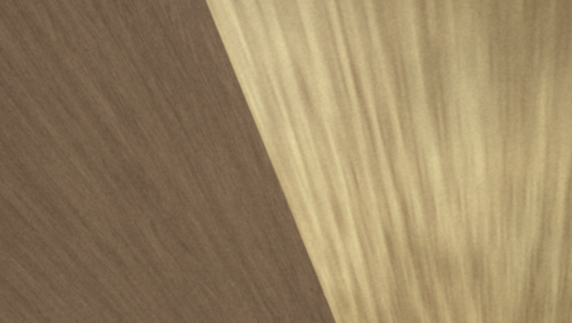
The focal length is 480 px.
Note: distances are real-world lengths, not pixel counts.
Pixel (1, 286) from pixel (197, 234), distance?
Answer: 84.4 cm.
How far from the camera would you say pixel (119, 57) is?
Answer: 112 cm.
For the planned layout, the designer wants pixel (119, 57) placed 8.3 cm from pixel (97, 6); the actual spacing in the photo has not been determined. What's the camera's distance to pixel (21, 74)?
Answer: 118.1 cm.
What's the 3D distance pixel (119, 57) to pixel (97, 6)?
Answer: 11.8 cm.
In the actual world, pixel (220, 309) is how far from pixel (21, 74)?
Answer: 99.1 cm.
